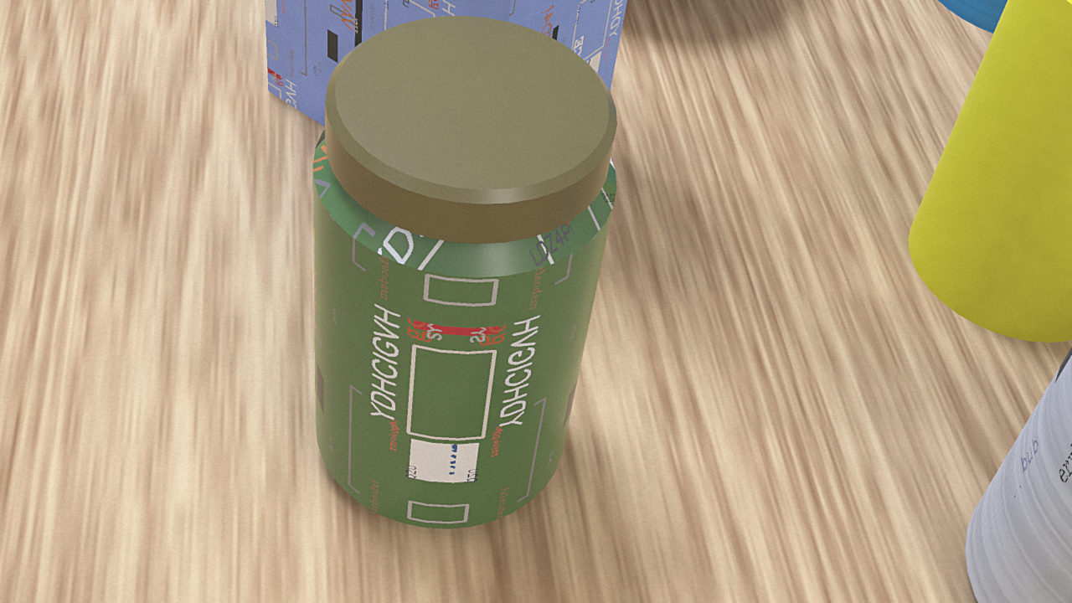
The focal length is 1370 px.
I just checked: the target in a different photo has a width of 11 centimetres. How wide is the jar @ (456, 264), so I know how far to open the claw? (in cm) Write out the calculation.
Depth ≈ 30.6 cm
Edge pixels: (313, 245), (593, 299)
Size in the image = √((593 - 313)² + (299 - 245)²) = 285 px
Actual size = depth × size in the image / focal length = 30.6 × 285 / 1370 = 6.4 cm
